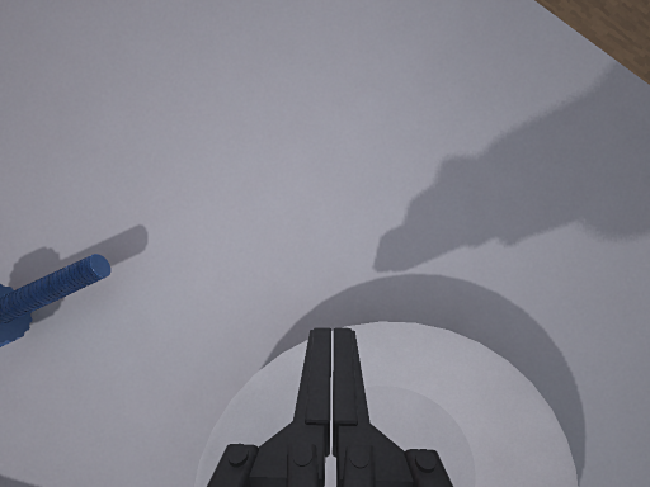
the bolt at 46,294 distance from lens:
13.7 centimetres.
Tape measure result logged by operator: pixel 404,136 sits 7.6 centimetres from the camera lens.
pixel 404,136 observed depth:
7.6 centimetres.
